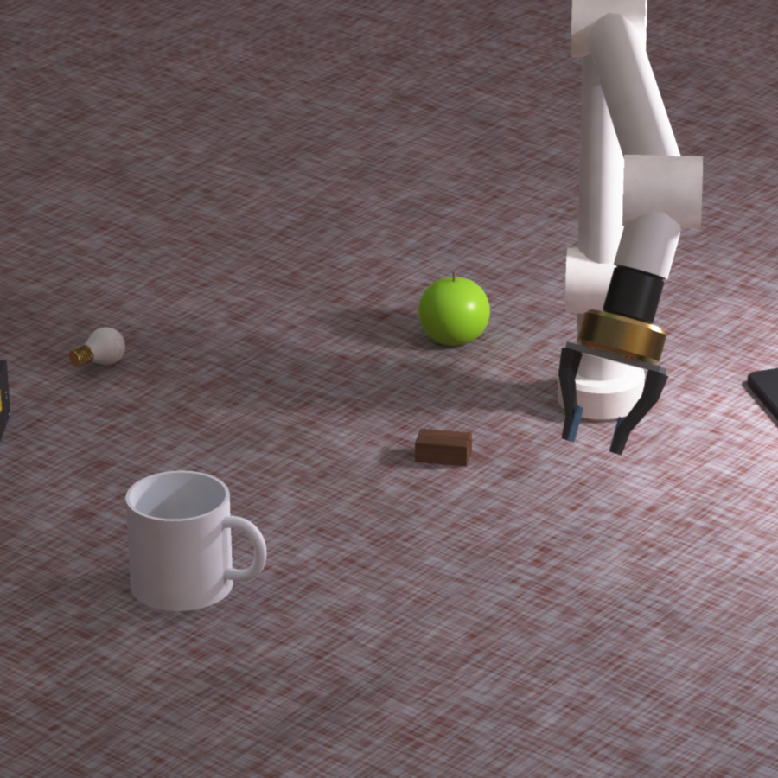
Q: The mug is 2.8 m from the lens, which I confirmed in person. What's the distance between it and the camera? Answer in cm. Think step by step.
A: Distance = 280.0 cm, as given
There's nothing to calculate: the depth is 280.0 cm.
